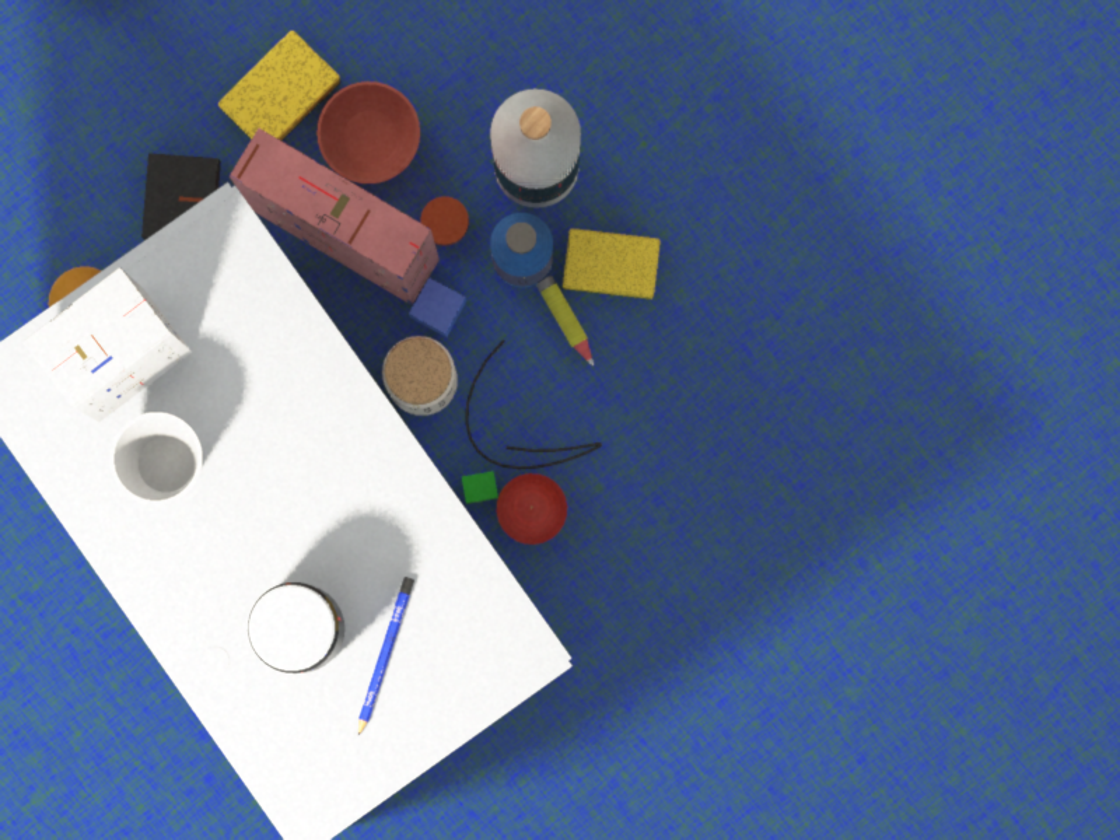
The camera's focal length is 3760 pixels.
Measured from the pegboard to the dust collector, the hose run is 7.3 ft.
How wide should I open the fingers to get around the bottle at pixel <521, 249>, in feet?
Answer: 0.2
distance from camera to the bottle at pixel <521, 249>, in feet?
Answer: 12.2
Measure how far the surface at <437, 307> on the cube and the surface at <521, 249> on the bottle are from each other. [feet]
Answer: 0.6
